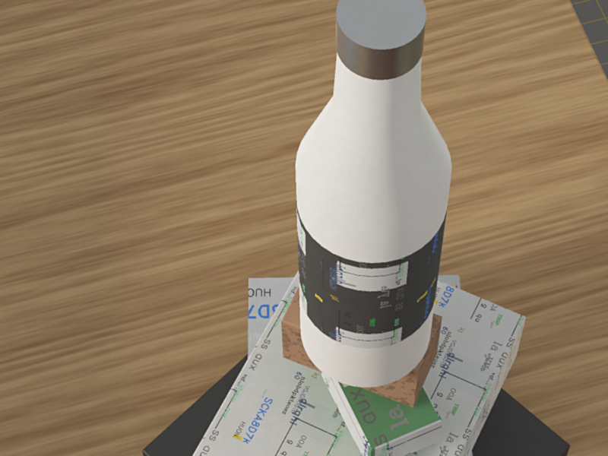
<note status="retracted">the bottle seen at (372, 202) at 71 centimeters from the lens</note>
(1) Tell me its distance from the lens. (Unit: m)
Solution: 0.564 m
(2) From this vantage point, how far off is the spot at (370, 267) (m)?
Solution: 0.596 m
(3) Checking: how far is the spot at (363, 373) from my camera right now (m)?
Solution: 0.68 m
